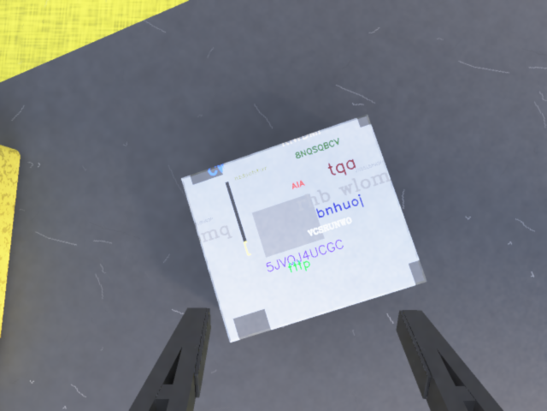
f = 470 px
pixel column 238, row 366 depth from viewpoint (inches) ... 8
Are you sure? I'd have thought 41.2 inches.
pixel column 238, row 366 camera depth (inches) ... 8
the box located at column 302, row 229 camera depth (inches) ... 6.6
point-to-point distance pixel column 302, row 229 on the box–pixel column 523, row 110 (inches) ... 4.4
